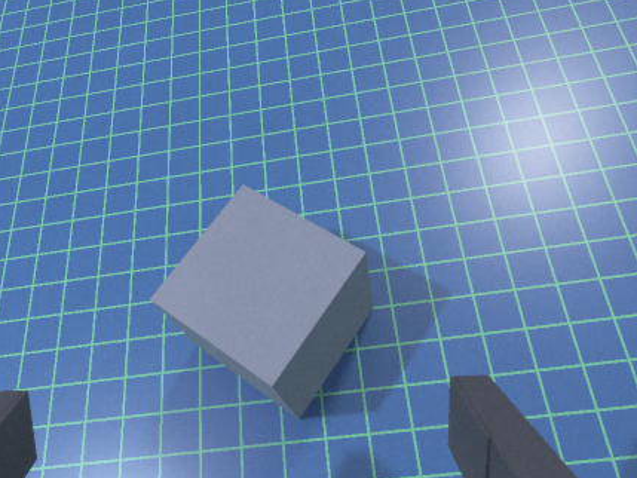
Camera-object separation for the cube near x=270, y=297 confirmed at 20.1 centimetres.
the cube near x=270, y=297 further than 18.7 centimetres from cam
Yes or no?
yes

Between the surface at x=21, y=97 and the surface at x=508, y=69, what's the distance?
~26.7 centimetres

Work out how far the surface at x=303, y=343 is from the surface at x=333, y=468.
~6.1 centimetres

